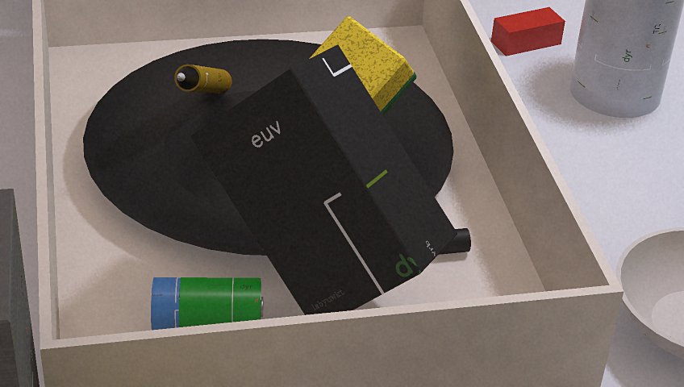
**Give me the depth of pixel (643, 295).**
0.786m

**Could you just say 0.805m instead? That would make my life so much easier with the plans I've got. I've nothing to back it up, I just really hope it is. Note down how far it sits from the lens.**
0.786m

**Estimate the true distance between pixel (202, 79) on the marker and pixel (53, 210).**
0.127m

